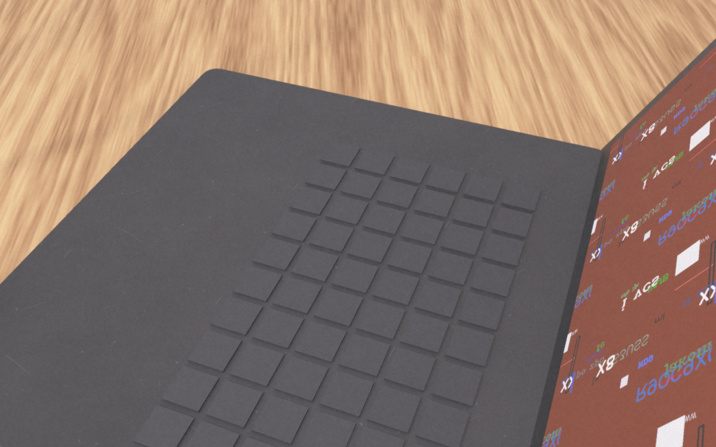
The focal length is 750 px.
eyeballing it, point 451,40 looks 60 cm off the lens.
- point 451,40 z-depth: 49 cm
